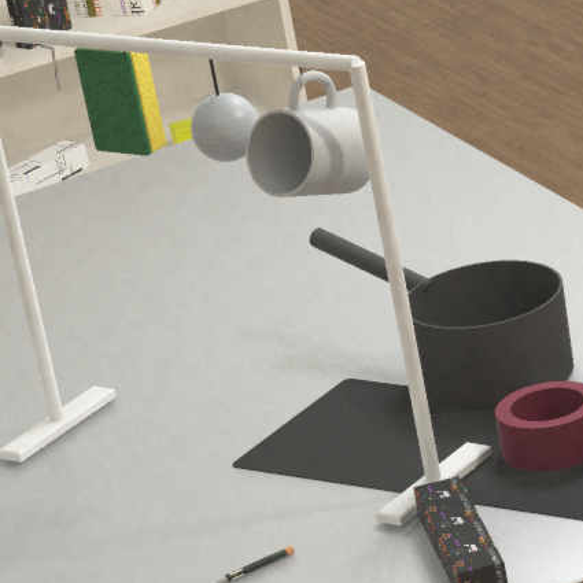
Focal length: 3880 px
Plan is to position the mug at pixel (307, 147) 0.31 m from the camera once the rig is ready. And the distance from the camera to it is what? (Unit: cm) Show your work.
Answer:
Physical size ≈ 11.2 cm
Edges: (245, 147), (360, 126)
Apparent size = √((360 − 245)² + (147 − 126)²) = 117 px
Depth = focal length × physical size / apparent size = 3880 × 11.2 / 117 = 371.4 cm
